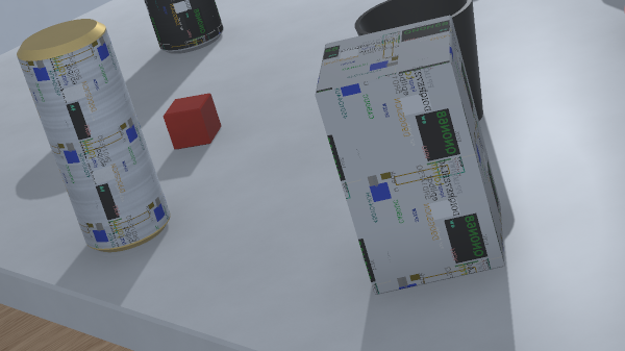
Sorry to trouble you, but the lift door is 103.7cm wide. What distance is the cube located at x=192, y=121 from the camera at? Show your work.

Real size ≈ 3.4 cm
Edge pixels: (168, 129), (217, 113)
Size in pixels = √((217 - 168)² + (129 - 113)²) = 52 px
Focal length ≈ 1640 px
Depth = focal length × real size / size in pixels = 1640 × 3.4 / 52 = 107.2 cm
